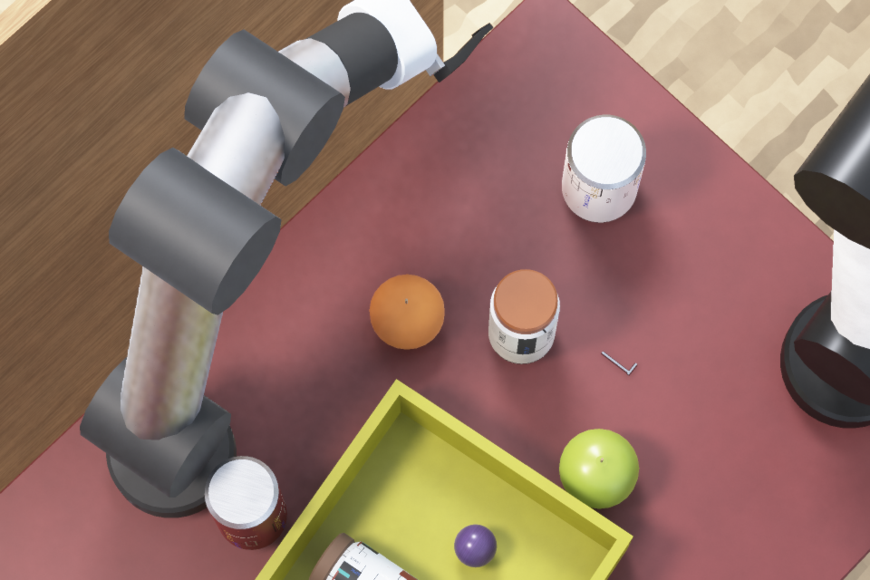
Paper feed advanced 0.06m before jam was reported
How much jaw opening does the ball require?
About 0.04m across.
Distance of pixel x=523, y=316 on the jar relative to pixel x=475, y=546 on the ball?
~0.22m
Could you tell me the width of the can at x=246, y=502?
Maybe 0.06m.
